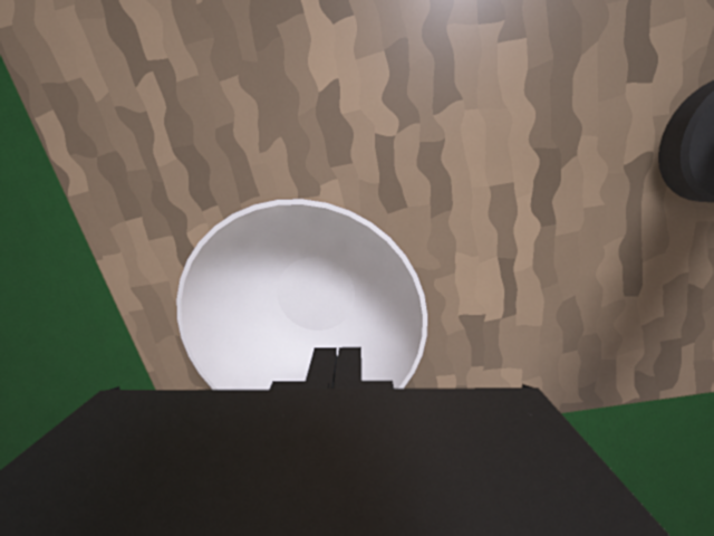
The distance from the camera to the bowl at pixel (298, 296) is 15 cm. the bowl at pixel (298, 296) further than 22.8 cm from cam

nope

